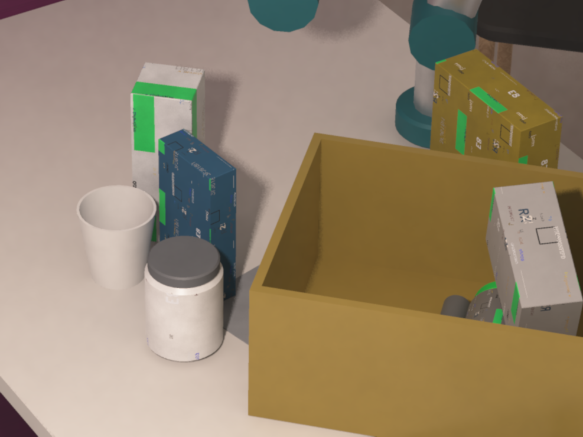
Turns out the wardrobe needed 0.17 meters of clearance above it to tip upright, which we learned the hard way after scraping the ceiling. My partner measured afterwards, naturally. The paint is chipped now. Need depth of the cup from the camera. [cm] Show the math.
Physical size ≈ 7.7 cm
Opposite edges: (82, 237), (151, 237)
Size in the image = 151 - 82 = 69 px
Focal length ≈ 2440 px
Depth = focal length × physical size / size in the image = 2440 × 7.7 / 69 = 272.3 cm
